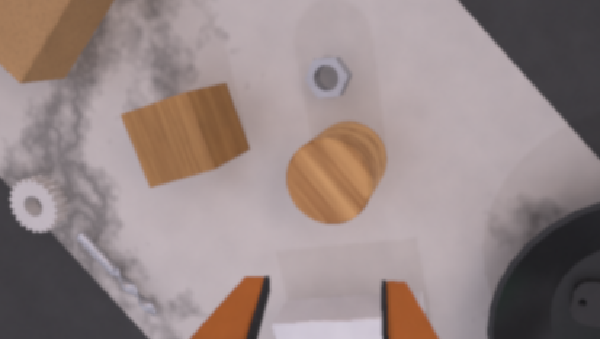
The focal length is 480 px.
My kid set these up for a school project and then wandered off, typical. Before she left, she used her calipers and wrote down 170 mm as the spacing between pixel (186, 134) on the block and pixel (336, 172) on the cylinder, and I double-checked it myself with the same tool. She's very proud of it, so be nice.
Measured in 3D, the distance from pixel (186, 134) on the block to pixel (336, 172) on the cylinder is 170 mm.
